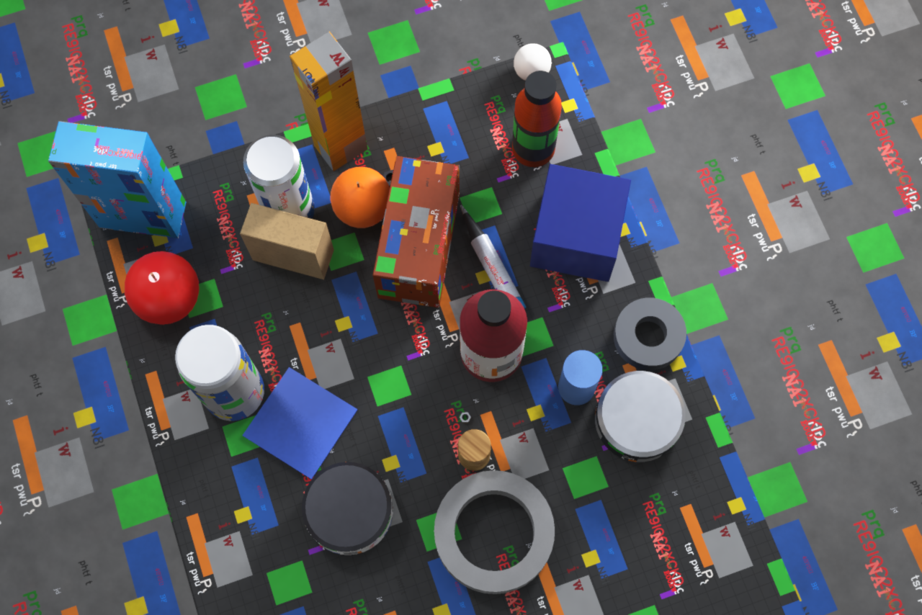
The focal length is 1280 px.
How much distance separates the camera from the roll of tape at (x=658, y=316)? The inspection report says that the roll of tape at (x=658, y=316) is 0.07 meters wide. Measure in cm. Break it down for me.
True span: about 7.0 cm (as stated)
Edges: (618, 318), (681, 349)
Apparent span = sqrt((681 - 618)^2 + (349 - 318)^2) = 70 px
Distance = focal length * true span / apparent span = 1280 * 7.0 / 70 = 128.0 cm
